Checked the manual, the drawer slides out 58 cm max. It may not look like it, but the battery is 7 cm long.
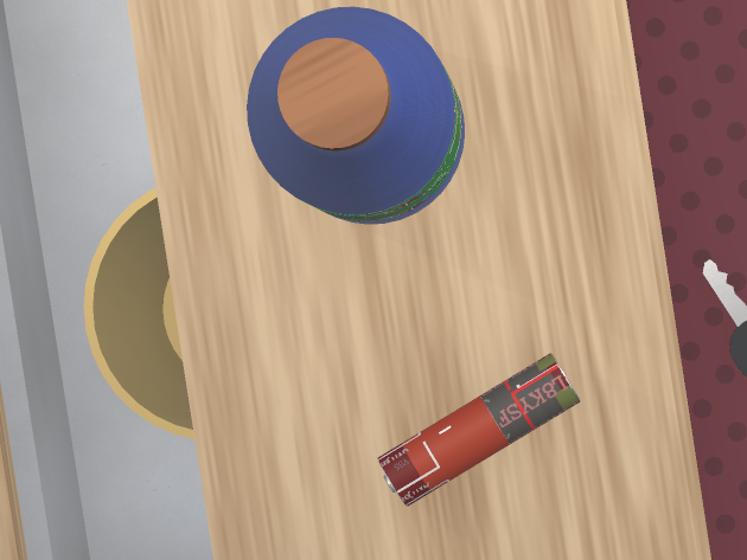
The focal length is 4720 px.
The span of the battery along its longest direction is 7 cm.
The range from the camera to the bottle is 136 cm.
